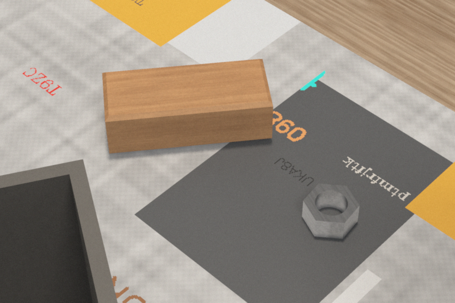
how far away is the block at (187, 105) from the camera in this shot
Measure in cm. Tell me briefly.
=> It's 34.9 cm away.
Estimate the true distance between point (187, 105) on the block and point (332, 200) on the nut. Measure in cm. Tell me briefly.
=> I get 5.9 cm.
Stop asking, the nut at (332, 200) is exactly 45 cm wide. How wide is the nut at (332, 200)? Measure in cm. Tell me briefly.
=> 45 cm can't be right. It looks like about 1.8 cm.
